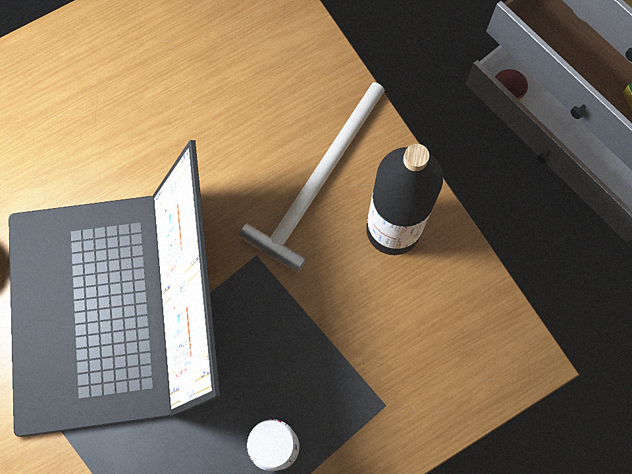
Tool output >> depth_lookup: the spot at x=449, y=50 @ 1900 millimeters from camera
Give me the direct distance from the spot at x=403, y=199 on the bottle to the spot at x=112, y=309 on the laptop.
448 millimeters
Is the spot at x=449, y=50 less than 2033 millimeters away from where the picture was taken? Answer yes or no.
Yes
